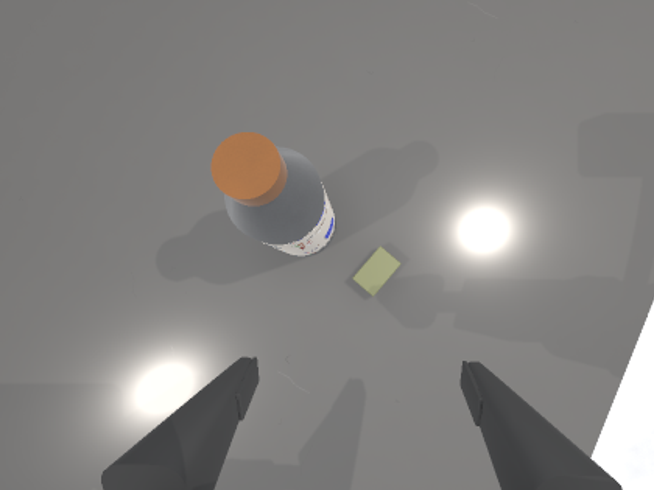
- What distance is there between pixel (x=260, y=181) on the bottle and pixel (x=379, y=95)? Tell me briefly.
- Somewhere around 203 mm.
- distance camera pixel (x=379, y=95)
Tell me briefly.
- Maybe 303 mm.
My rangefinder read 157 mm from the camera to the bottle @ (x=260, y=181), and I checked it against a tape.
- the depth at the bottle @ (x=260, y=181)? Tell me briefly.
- The depth is 157 mm.
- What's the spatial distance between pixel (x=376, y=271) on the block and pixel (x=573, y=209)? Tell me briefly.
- 187 mm
